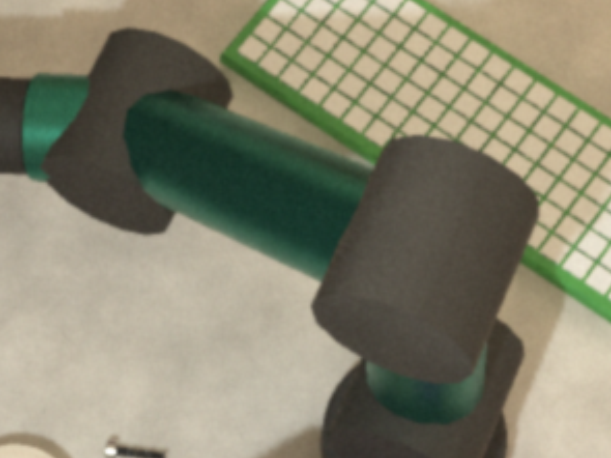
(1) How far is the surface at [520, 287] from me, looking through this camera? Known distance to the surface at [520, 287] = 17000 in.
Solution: Roughly 60.3 in. The 17000 in figure must have the wrong number or unit.
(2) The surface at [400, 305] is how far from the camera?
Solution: 44.6 in
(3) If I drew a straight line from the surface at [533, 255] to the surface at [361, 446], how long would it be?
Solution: 9.6 in
